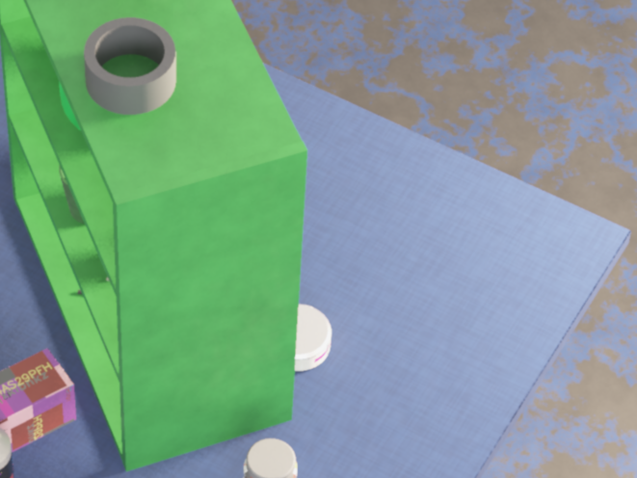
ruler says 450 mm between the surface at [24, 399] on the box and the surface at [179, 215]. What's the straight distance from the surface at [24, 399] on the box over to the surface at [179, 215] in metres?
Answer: 0.45
